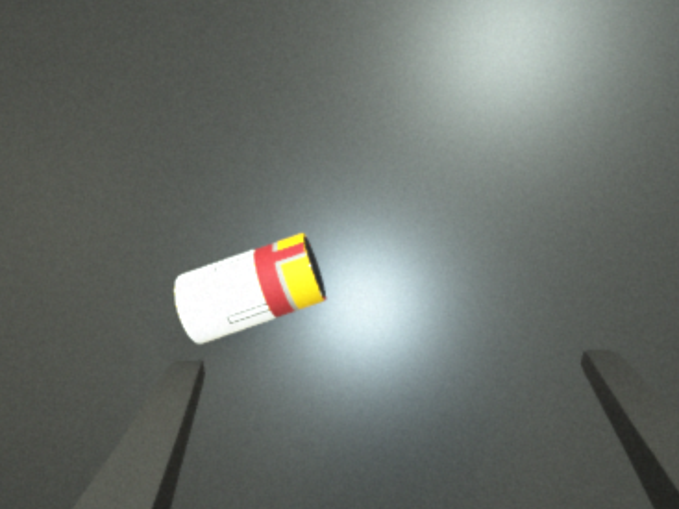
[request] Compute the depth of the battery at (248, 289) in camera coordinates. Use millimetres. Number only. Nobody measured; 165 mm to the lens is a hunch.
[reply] 231
